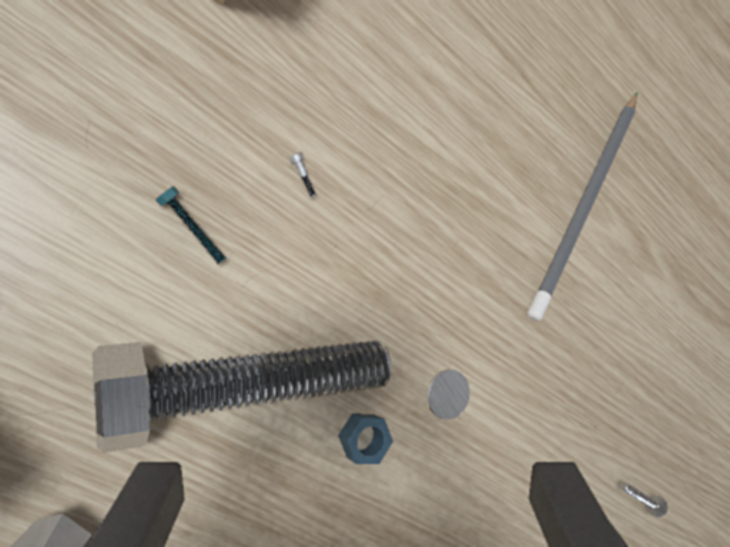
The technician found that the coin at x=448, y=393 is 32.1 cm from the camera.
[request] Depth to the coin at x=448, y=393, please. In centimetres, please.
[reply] The camera is separated from the coin at x=448, y=393 by 32.1 cm.
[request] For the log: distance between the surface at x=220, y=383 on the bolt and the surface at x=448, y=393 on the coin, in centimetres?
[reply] A string stretched from the surface at x=220, y=383 on the bolt to the surface at x=448, y=393 on the coin would measure 13.6 cm.
